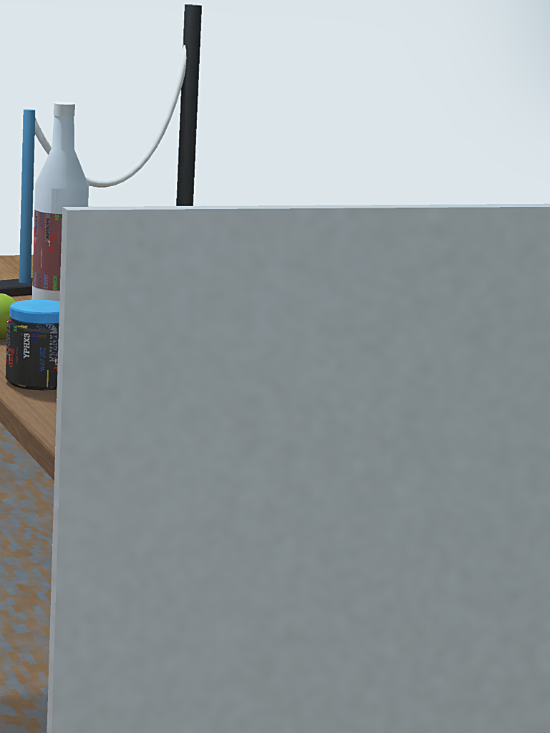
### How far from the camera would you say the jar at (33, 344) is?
The jar at (33, 344) sits about 256 centimeters away.

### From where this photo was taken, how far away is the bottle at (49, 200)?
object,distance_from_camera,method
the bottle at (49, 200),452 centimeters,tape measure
You said it's 452 centimeters.

